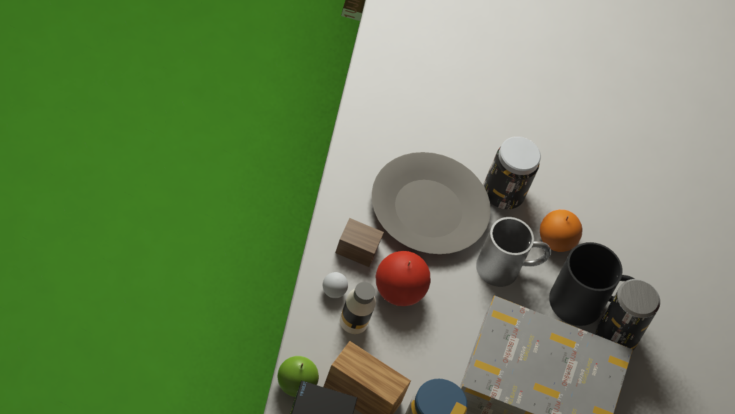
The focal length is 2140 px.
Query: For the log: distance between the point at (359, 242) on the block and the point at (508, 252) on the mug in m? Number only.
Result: 0.22
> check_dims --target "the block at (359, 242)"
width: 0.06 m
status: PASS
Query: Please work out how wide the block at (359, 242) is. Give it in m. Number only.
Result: 0.06
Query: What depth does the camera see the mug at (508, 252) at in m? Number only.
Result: 3.41
